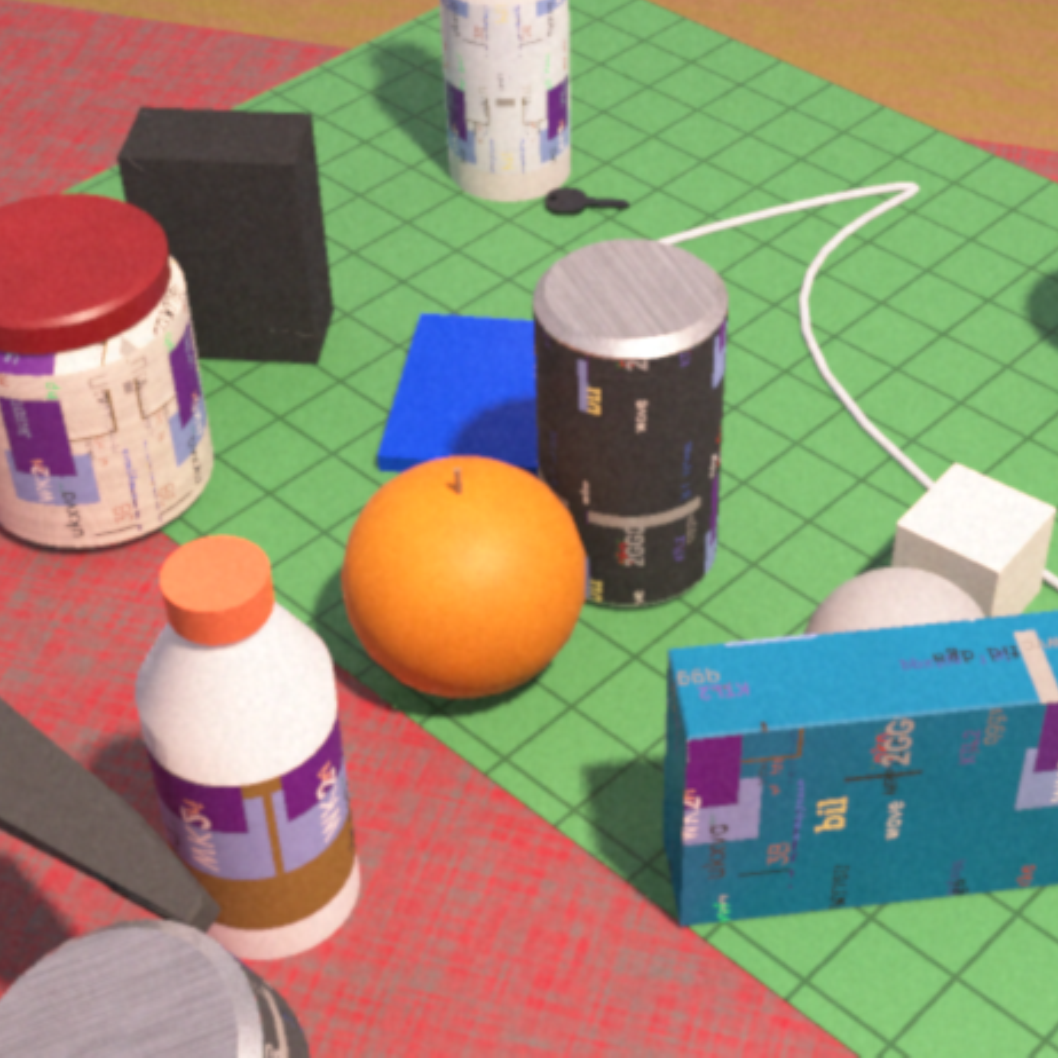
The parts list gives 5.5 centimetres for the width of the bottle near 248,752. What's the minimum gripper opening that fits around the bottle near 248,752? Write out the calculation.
Physical span ≈ 5.5 cm (from the question)
Answer: 5.5 cm
